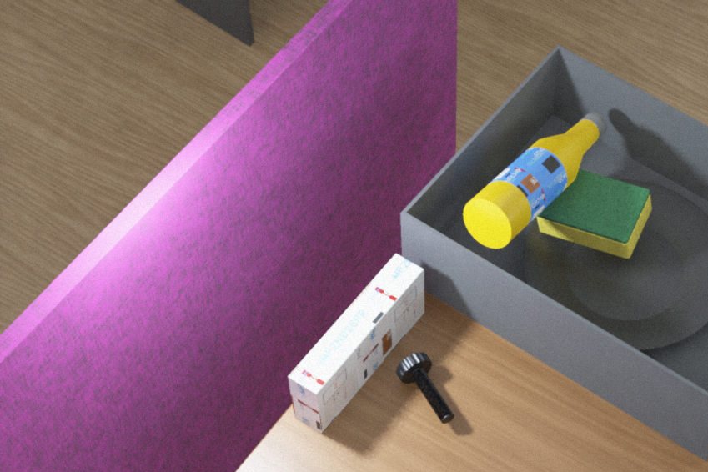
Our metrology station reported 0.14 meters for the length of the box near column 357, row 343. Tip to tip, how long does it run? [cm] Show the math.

True size = 14.0 cm (your figure)
No estimate is needed, so the answer is 14.0 cm.
